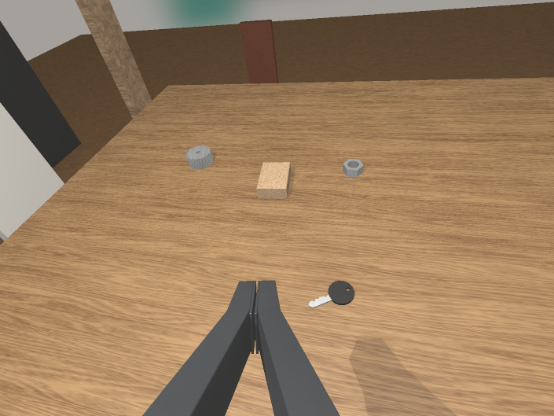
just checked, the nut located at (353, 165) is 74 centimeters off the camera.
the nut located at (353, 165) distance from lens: 74 centimeters
